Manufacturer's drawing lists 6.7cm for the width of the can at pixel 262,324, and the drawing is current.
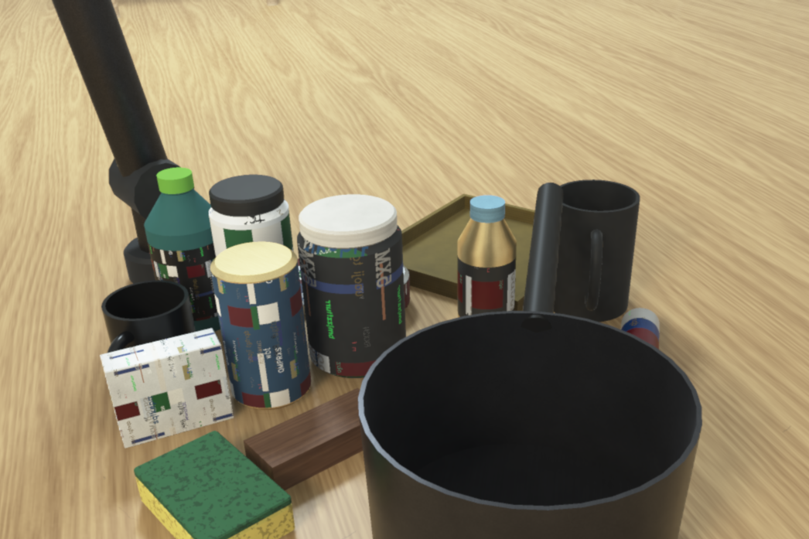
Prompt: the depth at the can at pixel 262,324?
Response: The camera is 69cm from the can at pixel 262,324.

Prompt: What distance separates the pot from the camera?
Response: The camera is 68.4cm from the pot.

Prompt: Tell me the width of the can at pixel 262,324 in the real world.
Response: It's 6.7cm, as stated.

